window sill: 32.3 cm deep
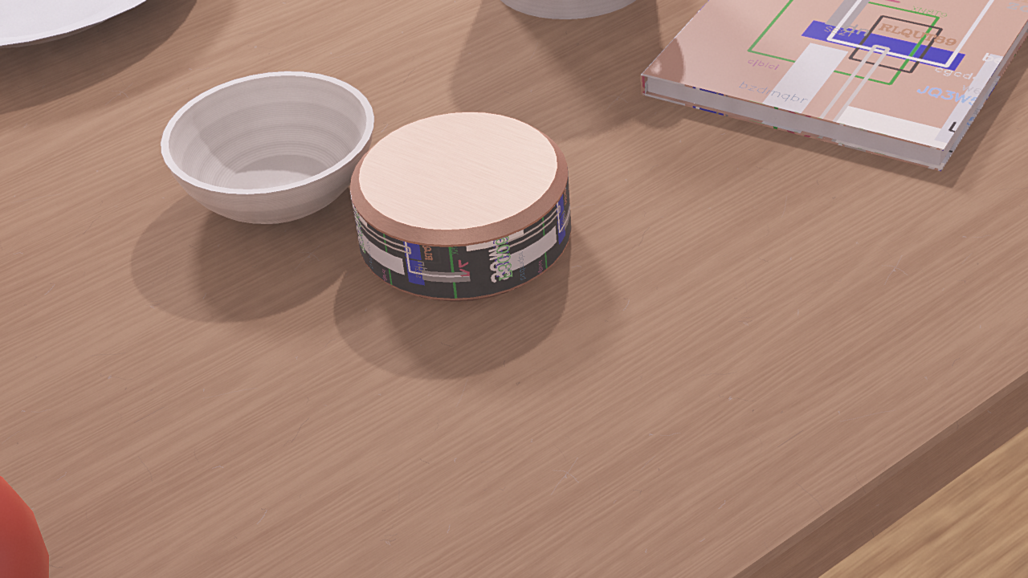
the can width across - 8.2 cm
